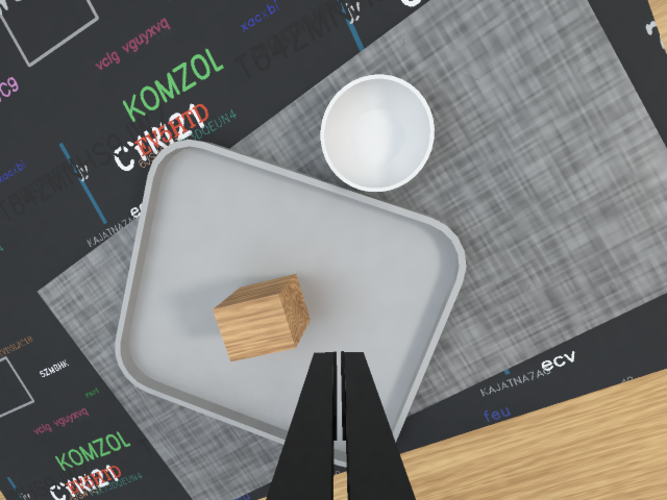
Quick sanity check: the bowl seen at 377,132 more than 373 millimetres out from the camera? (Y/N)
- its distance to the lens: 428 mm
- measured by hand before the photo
Y.
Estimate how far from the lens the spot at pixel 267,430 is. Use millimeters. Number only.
511
